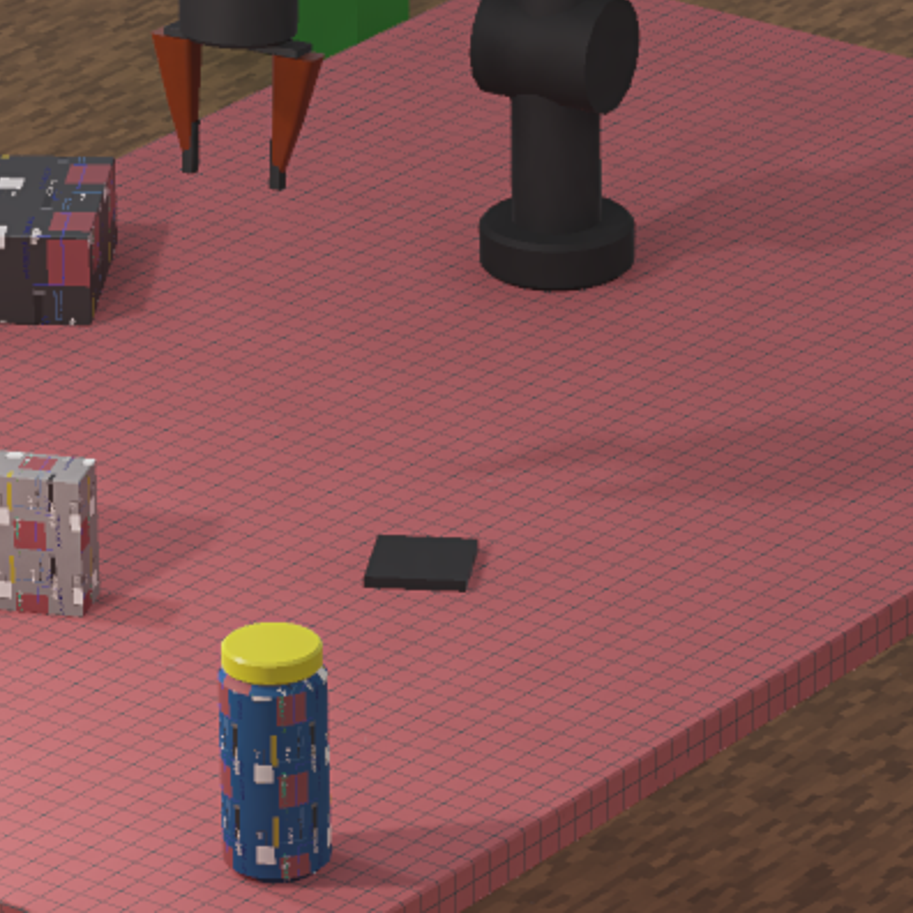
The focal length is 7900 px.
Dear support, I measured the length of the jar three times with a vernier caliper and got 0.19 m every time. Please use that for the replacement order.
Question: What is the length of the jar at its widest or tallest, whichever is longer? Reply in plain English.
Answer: The overall length of the jar works out to 0.19 m.

